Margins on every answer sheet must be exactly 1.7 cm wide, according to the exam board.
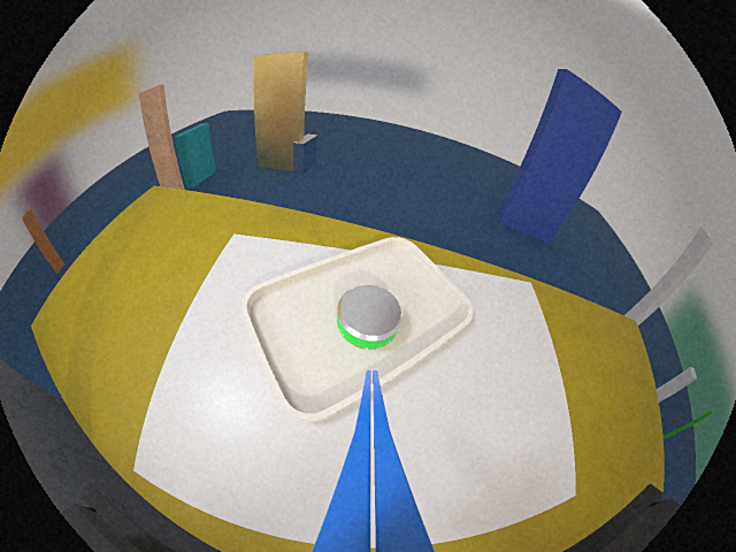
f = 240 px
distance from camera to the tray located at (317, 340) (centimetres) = 29.9
